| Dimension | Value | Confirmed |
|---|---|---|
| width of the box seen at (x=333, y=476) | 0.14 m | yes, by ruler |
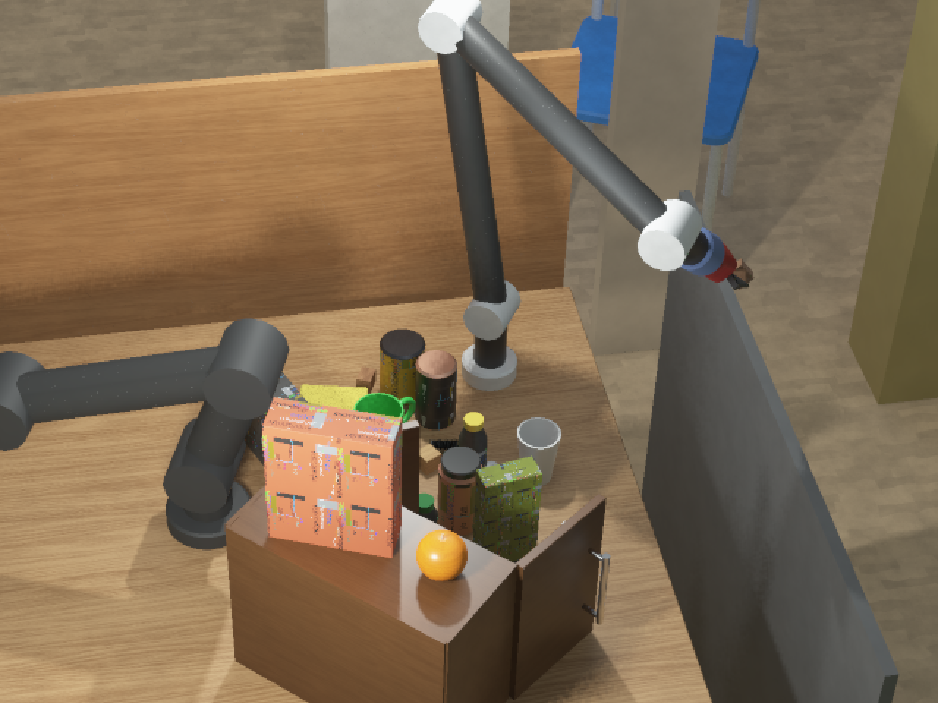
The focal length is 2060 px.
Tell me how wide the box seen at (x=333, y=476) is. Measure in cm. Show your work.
Actual size: about 14.0 cm (as stated)
There's nothing to calculate: the width is 14.0 cm.
